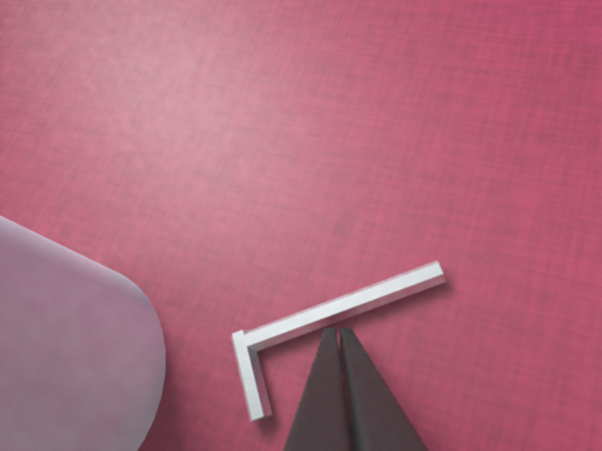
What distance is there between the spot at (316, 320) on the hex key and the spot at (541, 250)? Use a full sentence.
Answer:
The distance from the spot at (316, 320) on the hex key to the spot at (541, 250) is 60 mm.
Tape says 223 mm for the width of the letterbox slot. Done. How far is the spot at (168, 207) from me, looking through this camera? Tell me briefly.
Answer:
The depth of the spot at (168, 207) is 163 mm.
